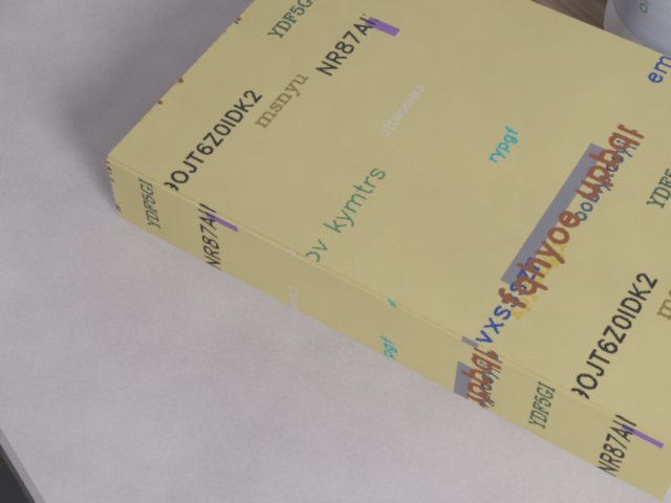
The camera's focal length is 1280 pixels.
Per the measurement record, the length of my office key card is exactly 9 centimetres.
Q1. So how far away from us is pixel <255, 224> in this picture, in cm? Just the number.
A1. 35

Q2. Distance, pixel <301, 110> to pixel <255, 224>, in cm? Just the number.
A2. 4

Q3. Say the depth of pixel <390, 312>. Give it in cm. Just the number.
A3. 34

